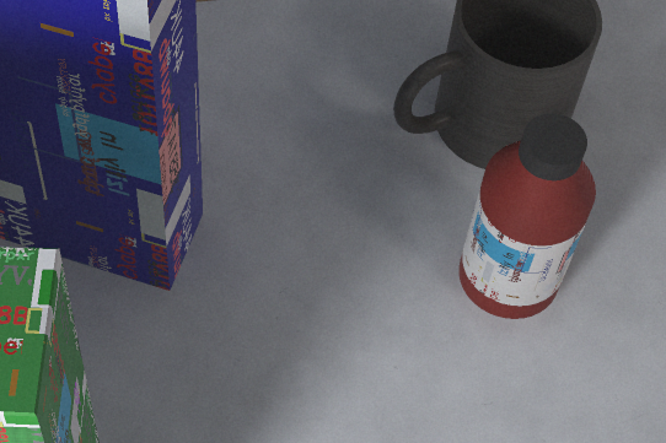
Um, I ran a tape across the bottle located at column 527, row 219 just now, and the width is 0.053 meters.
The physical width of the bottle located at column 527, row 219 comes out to 0.053 meters.
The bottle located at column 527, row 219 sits 0.665 meters from the camera.
